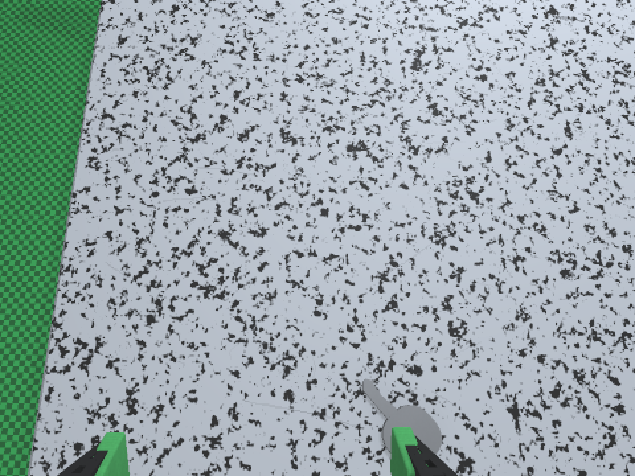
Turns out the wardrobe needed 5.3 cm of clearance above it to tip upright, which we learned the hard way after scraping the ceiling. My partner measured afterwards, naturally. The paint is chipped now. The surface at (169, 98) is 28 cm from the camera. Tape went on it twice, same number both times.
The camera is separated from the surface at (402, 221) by 26.9 cm.
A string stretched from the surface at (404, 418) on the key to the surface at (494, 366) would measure 5.4 cm.
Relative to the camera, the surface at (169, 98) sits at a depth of 28 cm.
